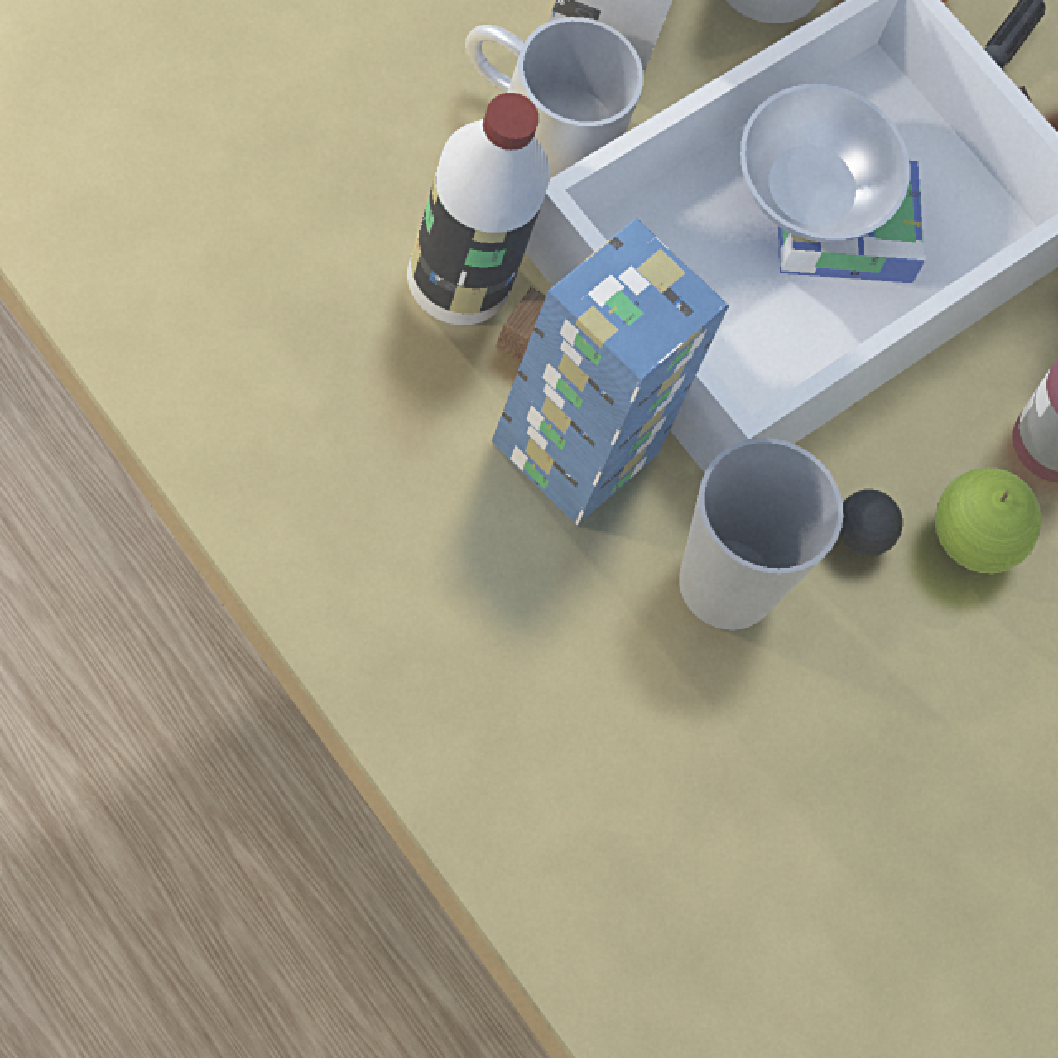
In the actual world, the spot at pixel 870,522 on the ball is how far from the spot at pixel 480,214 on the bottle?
Roughly 1 foot.

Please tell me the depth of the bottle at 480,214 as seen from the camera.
Roughly 6.6 feet.

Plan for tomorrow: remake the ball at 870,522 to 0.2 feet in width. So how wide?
Roughly 0.1 feet.

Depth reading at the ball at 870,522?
Roughly 6.8 feet.

